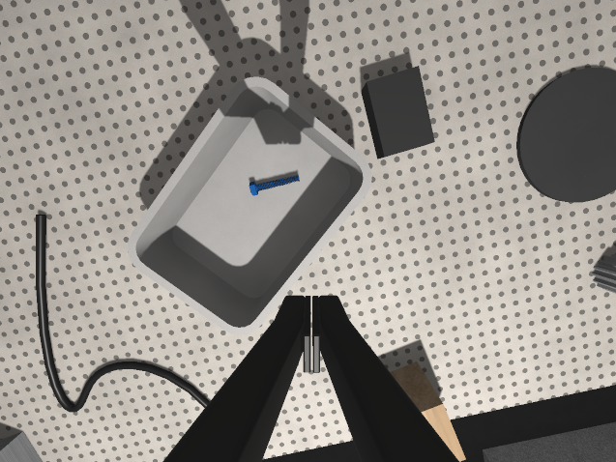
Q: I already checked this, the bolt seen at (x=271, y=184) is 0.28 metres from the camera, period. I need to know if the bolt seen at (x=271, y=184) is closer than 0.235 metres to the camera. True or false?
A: False.
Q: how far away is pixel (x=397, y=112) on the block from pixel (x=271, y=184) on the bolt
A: 0.131 metres.
